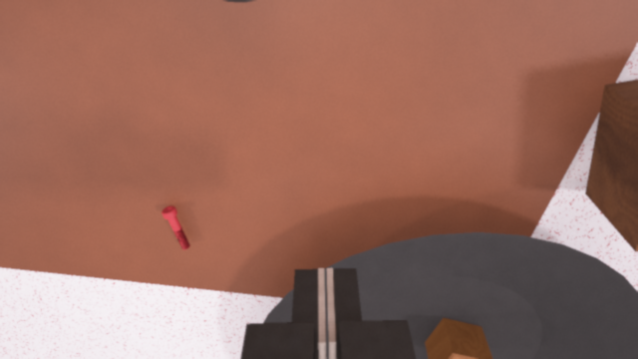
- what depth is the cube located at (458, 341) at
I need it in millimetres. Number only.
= 205
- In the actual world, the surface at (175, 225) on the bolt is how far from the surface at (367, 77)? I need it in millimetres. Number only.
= 106
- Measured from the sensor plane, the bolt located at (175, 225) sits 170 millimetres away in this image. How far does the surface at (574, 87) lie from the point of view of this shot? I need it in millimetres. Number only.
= 138
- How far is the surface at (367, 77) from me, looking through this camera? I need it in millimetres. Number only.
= 138
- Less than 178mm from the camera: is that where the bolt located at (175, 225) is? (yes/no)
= Yes.
